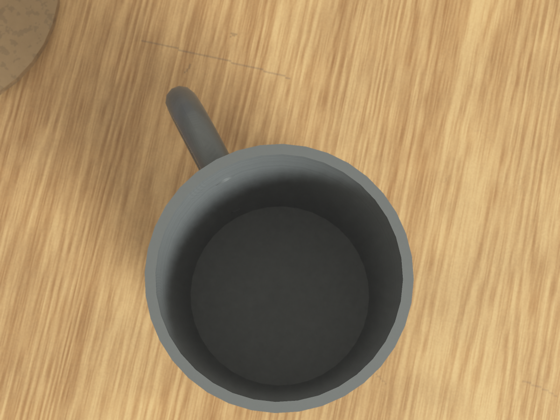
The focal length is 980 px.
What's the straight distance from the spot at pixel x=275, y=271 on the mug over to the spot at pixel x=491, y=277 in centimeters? 8.5
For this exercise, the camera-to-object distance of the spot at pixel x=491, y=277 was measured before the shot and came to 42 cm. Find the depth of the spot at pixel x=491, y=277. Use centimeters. 42
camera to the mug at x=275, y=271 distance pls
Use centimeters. 41.6
